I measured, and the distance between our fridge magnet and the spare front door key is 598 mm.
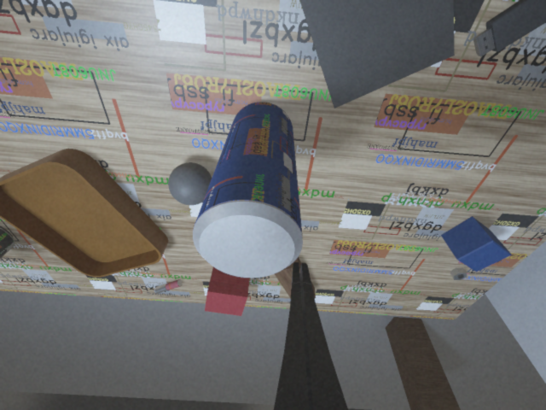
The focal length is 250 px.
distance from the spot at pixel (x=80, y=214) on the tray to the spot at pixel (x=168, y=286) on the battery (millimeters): 151
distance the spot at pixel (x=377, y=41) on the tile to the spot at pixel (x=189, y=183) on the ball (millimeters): 177
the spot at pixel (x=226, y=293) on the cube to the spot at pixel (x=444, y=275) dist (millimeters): 298
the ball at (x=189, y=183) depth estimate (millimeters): 217
